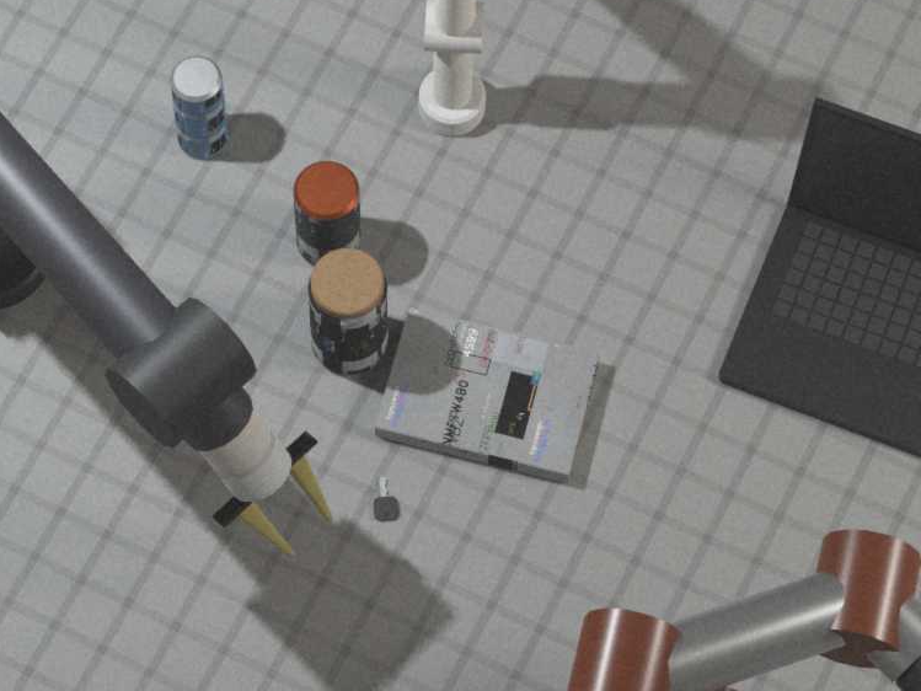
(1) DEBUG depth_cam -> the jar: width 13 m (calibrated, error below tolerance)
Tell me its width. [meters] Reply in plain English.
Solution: Roughly 0.07 m. The 13 m figure must have the wrong number or unit.
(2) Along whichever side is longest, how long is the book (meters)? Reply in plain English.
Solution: Estimated 0.2 m.
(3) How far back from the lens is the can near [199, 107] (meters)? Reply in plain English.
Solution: Roughly 3.32 m.
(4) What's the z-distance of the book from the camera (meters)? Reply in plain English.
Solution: That's 3.28 m.
